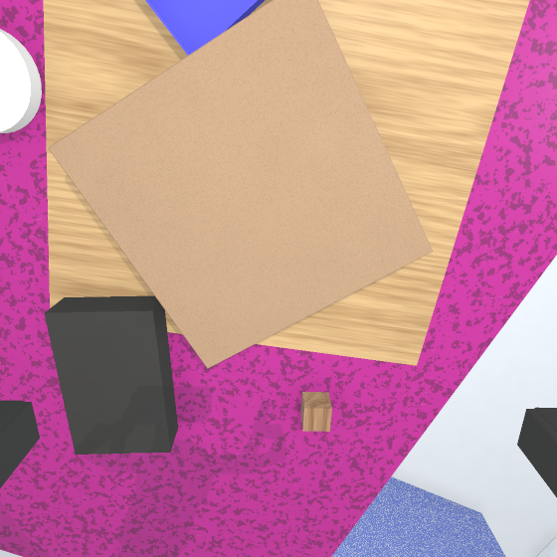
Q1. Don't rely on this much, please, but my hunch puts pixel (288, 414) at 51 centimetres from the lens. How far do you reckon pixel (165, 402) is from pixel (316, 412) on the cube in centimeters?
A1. 16.6 cm

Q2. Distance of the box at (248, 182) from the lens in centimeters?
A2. 34.7 cm

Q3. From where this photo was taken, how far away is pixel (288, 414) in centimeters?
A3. 49.8 cm

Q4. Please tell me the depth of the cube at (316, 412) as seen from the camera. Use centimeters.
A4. 46.1 cm

